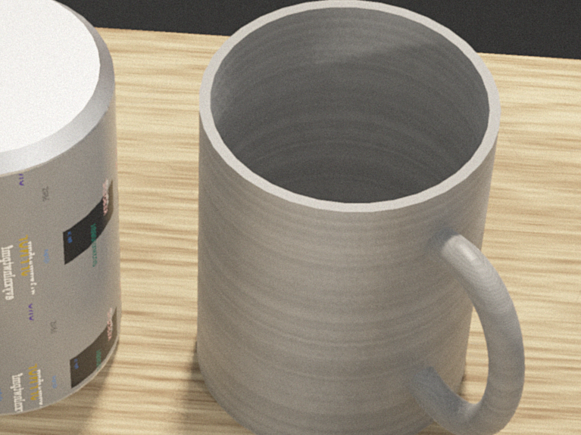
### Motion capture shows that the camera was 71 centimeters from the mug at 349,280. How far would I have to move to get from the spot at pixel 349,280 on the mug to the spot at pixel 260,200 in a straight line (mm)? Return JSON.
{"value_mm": 39}

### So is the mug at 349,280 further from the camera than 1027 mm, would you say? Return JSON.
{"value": false}

